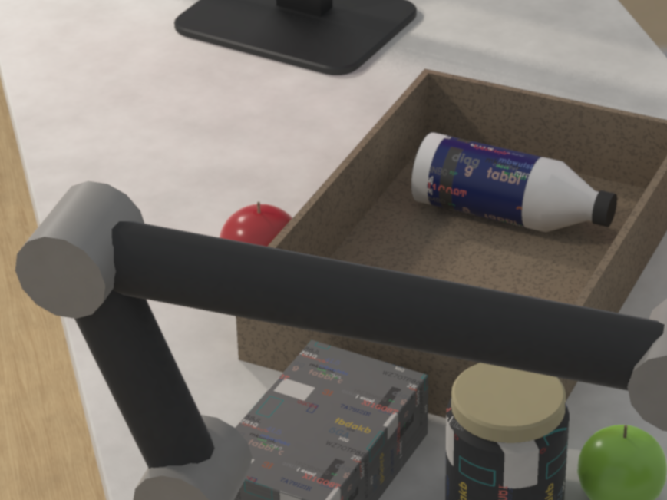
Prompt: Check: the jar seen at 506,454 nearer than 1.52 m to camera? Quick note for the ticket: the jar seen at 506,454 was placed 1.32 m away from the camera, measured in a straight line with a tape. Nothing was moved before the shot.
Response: Yes

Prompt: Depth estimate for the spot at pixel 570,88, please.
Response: 1.91 m

